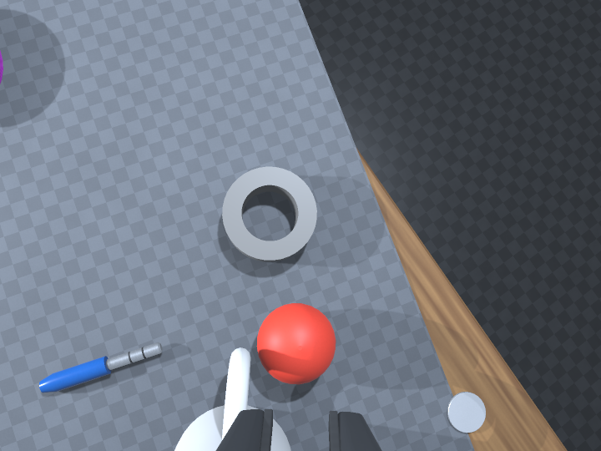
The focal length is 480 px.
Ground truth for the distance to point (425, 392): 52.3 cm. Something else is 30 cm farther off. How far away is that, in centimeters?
82.3 cm

